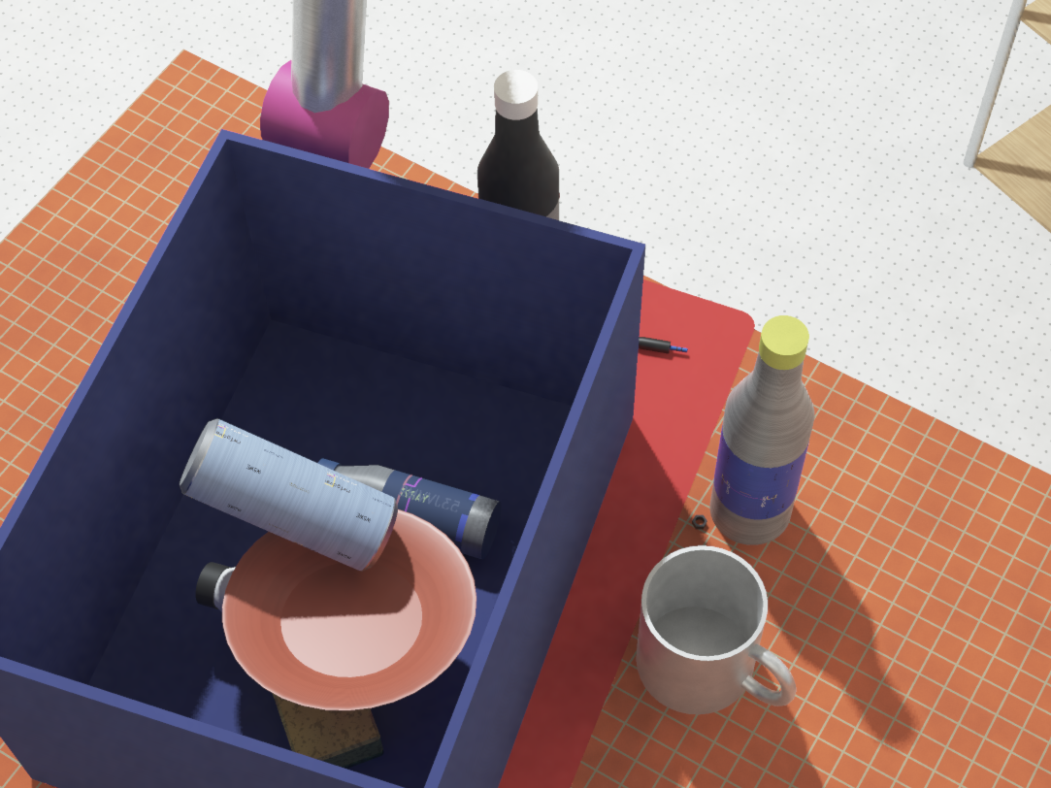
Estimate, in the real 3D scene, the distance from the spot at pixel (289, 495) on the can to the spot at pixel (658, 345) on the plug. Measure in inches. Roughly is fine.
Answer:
14 inches
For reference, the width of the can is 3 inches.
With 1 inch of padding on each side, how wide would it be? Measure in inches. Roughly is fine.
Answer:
5 inches
